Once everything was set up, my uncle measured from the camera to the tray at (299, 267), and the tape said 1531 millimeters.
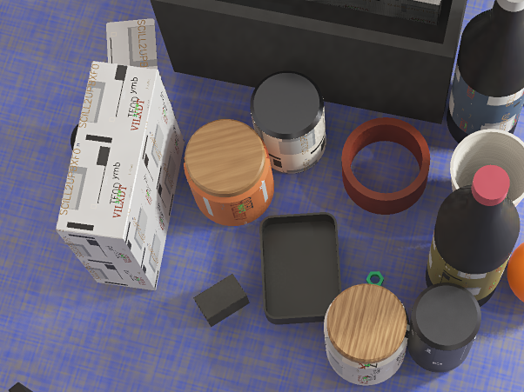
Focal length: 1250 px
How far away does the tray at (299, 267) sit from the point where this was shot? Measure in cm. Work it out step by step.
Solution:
Depth = 153.1 cm (as stated)
There's nothing to calculate: the depth is 153.1 cm.
